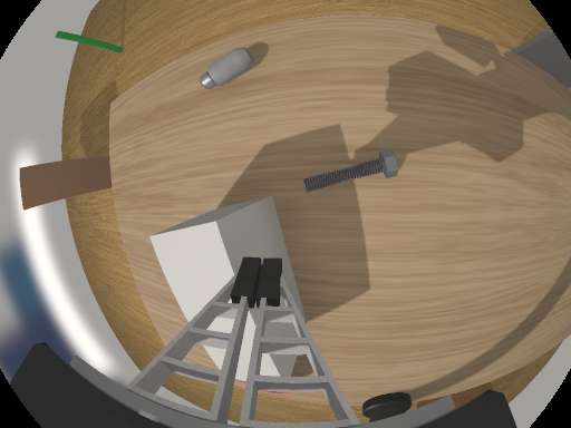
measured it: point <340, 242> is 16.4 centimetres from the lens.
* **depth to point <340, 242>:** 16.4 centimetres.
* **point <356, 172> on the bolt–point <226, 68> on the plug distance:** 13.4 centimetres.
